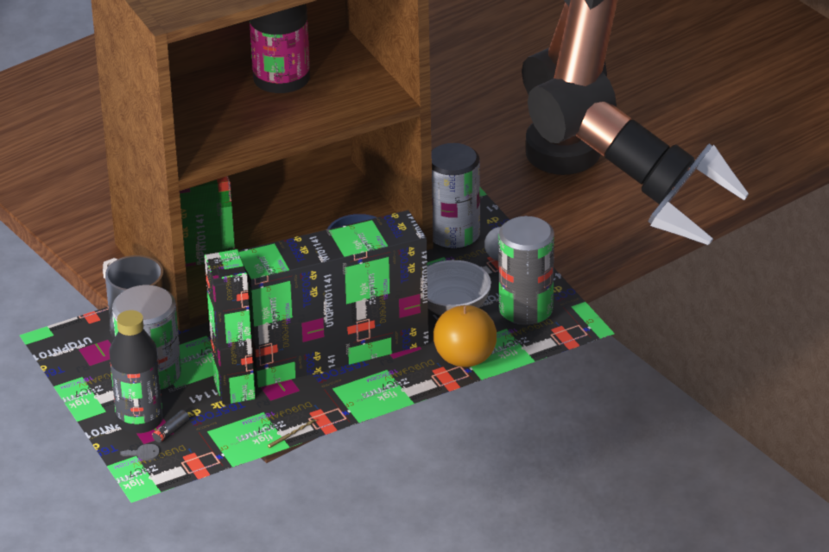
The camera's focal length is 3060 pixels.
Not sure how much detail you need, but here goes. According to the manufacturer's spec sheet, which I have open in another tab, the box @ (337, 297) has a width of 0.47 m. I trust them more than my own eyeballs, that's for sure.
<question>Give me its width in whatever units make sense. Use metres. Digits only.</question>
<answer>0.47</answer>
